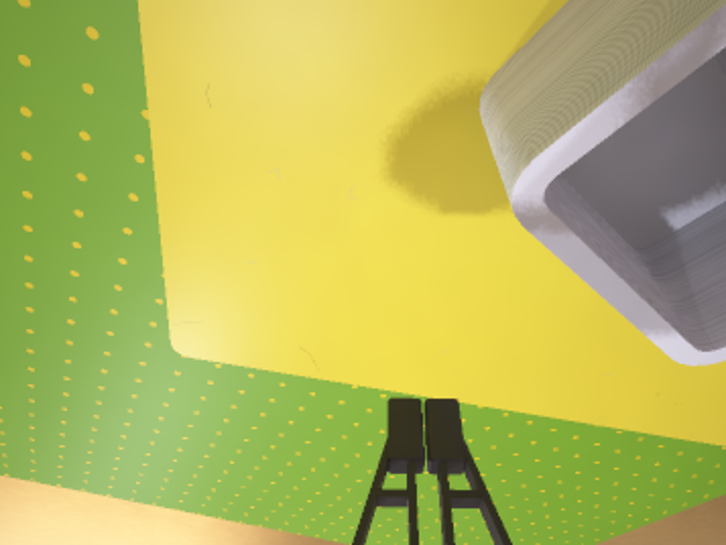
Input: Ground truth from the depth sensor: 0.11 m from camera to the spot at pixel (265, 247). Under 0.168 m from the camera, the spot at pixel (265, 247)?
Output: Yes
